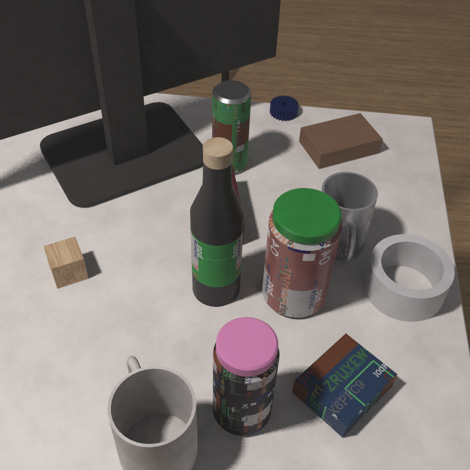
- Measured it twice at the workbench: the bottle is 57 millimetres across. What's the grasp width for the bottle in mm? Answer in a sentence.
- Edge to edge, the bottle spans 57 mm.
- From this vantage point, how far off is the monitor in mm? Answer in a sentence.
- The range from the camera to the monitor is 833 mm.
